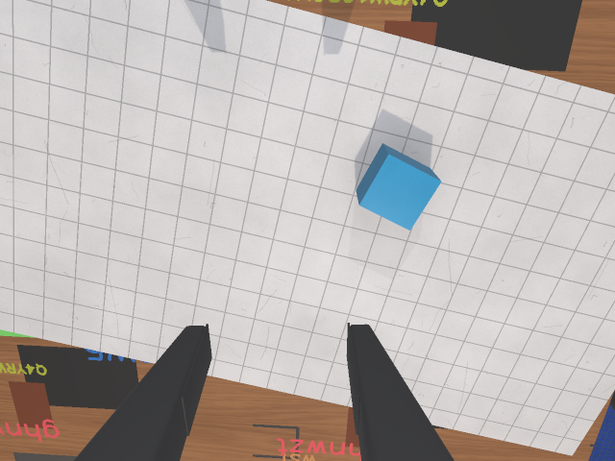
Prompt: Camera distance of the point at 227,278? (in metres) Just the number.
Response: 0.269

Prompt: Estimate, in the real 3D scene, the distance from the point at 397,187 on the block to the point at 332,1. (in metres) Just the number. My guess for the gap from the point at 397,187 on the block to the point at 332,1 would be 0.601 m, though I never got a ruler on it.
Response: 0.092

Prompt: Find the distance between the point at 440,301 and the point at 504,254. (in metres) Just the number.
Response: 0.045

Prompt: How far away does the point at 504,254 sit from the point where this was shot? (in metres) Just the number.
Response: 0.257

